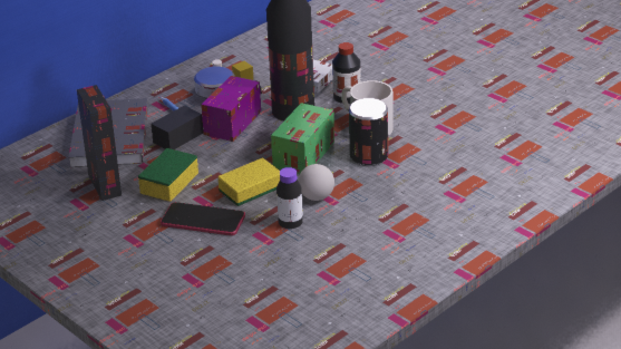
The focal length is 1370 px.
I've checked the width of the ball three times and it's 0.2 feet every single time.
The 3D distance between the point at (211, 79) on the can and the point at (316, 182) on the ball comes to 1.5 feet.
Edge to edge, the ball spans 0.2 feet.
